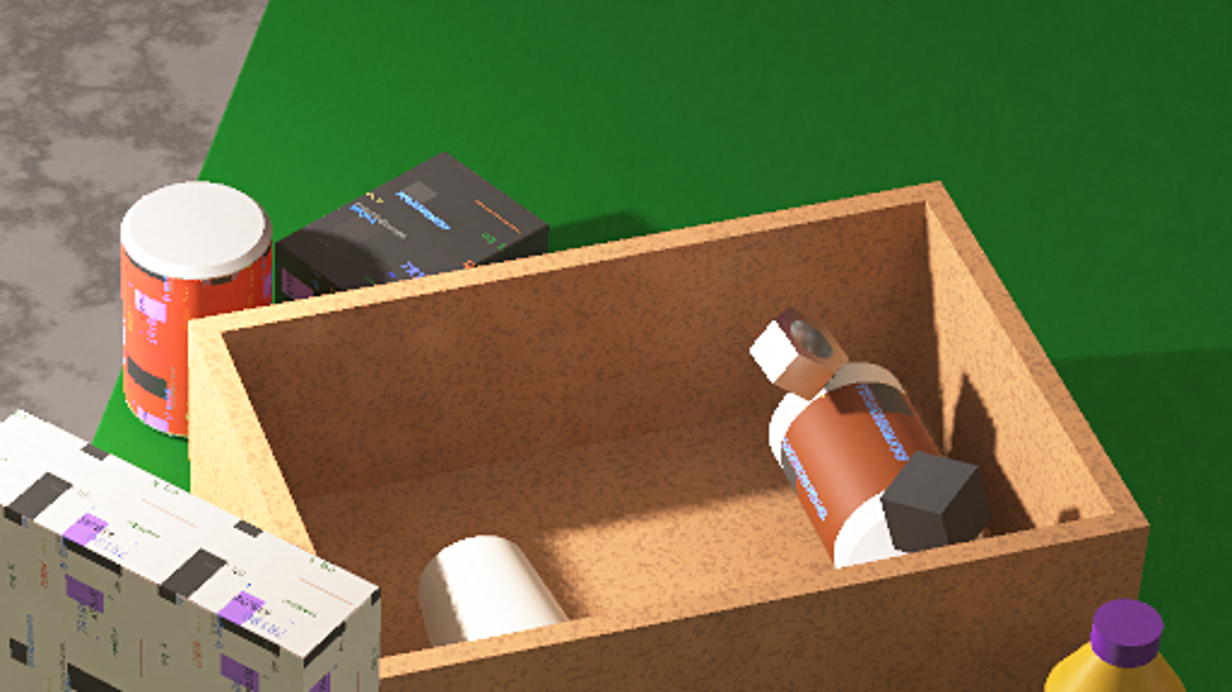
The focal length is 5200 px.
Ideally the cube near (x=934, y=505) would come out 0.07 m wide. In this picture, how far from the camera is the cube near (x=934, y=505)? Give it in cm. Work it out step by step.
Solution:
True size ~ 4.7 cm
Endpoints: (884, 508), (983, 488)
Size in pixels = sqrt((983 - 884)**2 + (508 - 488)**2) = 101 px
Distance = focal length * true size / size in pixels = 5200 * 4.7 / 101 = 242.0 cm
